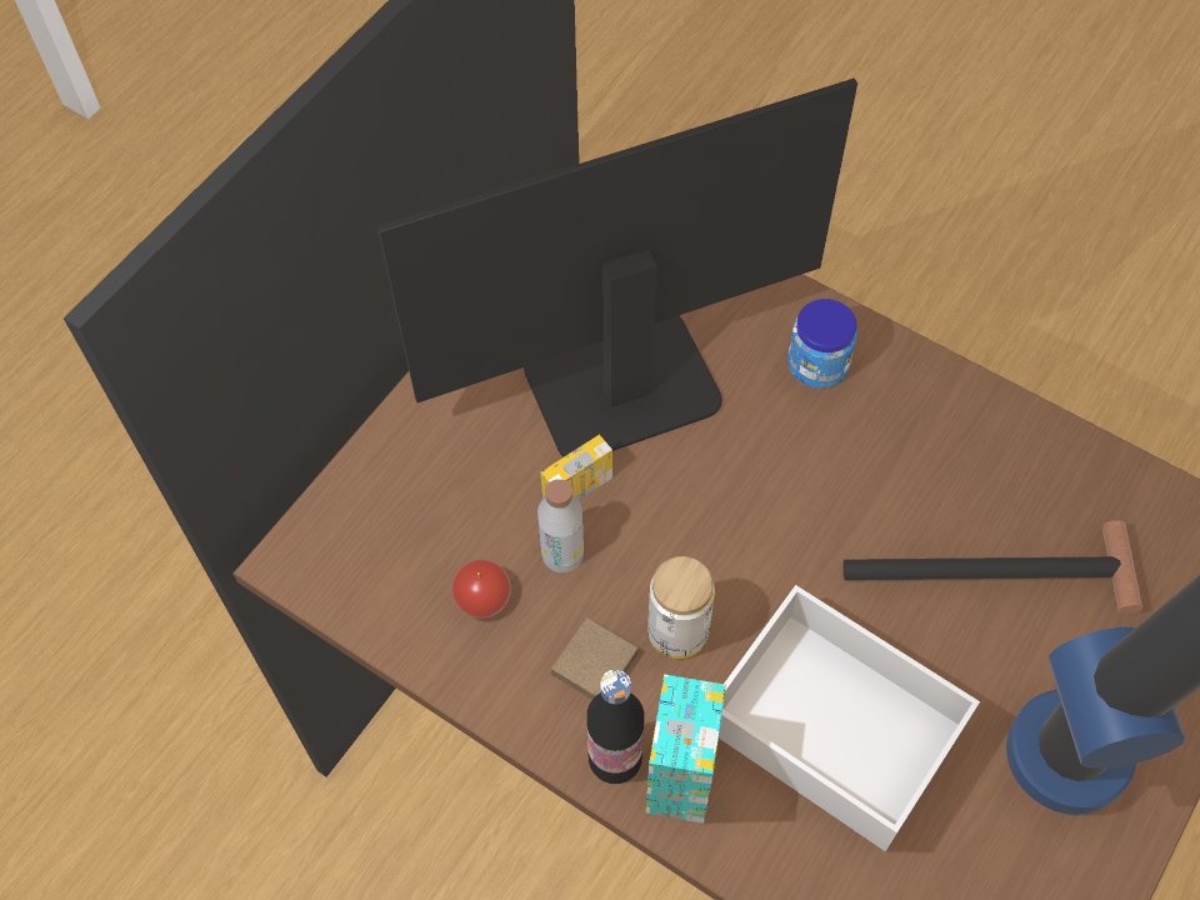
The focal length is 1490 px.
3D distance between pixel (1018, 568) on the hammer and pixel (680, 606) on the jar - 0.43 meters
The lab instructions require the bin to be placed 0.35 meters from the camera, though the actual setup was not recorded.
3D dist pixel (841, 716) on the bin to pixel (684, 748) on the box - 0.27 meters
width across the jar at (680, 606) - 0.07 meters
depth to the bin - 1.68 meters
